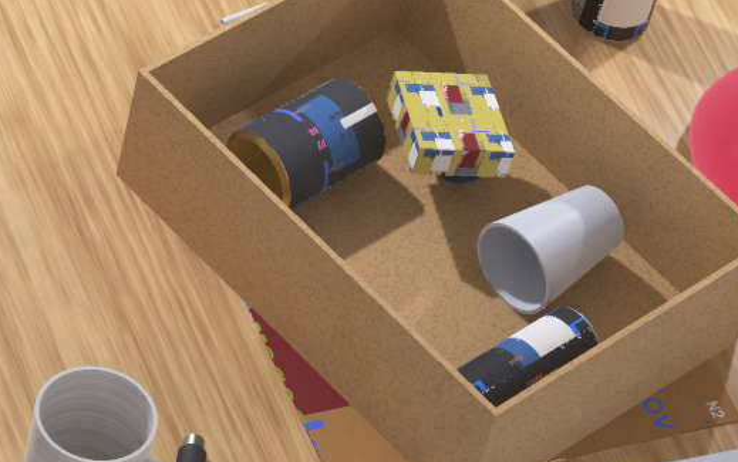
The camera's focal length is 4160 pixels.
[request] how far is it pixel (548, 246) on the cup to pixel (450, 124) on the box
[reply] 0.13 m.
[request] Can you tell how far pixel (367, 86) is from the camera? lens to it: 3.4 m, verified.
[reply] 3.4 m.
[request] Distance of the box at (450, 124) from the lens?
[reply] 3.26 m.
